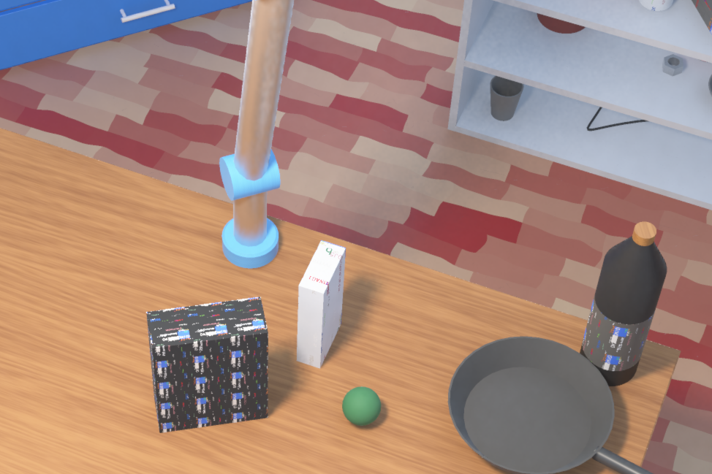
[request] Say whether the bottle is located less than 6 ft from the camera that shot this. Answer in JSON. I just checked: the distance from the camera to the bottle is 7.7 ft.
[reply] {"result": false}
